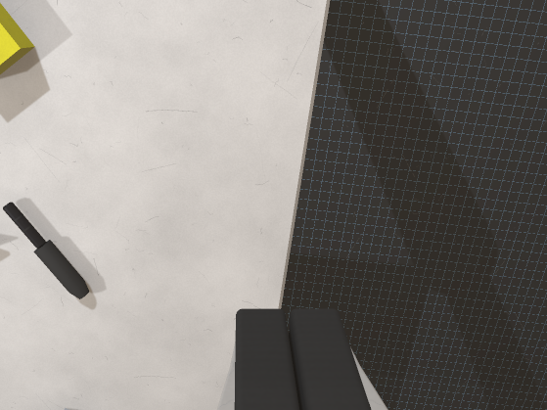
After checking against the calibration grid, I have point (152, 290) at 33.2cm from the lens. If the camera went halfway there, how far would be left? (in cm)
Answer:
16.6cm
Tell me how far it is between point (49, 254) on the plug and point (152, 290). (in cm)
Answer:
7.1cm
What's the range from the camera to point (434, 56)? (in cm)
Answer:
107.7cm
